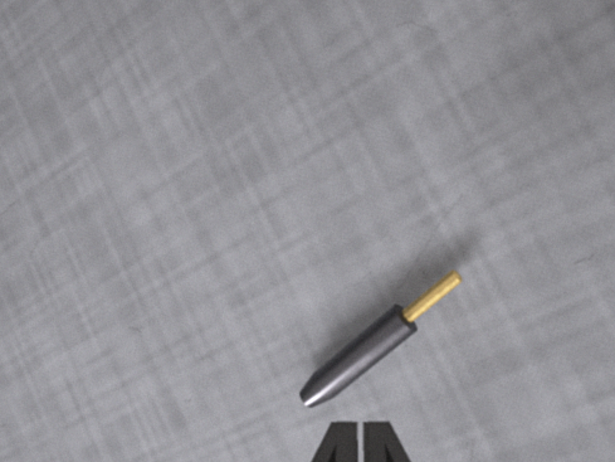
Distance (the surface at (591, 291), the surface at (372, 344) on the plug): 55 millimeters
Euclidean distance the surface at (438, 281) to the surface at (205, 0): 106 millimeters
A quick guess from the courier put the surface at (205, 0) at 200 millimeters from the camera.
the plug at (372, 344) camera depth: 156 millimeters
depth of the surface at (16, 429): 220 millimeters
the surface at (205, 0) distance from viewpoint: 182 millimeters
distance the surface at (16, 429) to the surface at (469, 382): 162 millimeters
